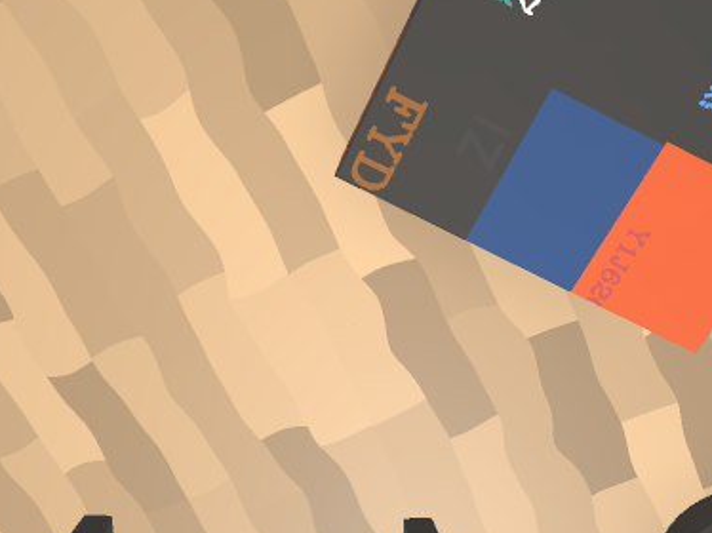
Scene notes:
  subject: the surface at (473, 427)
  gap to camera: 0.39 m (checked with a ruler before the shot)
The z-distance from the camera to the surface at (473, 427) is 0.39 m.
